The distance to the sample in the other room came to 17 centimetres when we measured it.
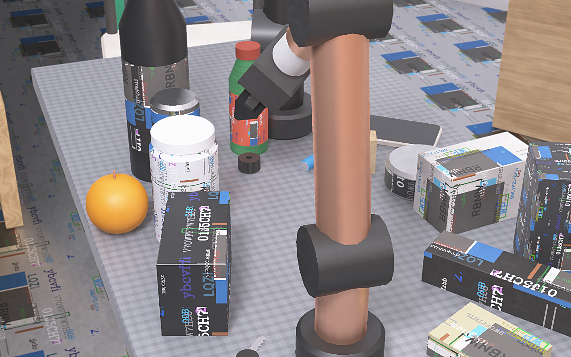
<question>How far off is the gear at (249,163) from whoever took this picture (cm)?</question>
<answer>112.3 centimetres</answer>
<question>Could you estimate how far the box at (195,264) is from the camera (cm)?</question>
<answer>82.8 centimetres</answer>
